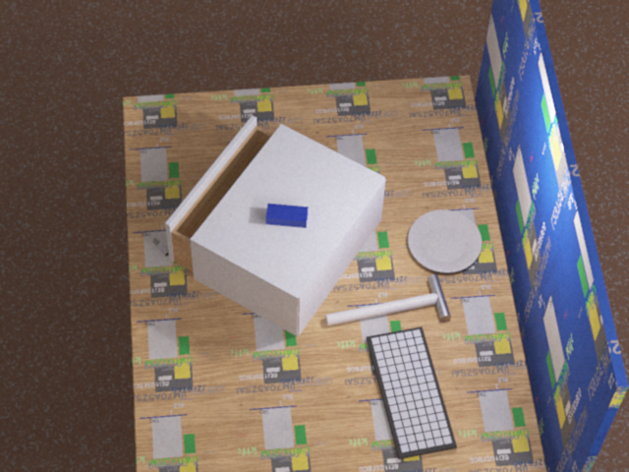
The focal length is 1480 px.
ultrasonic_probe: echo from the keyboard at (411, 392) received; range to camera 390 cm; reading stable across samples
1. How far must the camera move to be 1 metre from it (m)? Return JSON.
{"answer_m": 2.9}
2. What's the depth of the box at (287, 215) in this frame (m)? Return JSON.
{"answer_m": 3.92}
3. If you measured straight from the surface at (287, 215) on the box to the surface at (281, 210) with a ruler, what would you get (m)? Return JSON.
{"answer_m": 0.02}
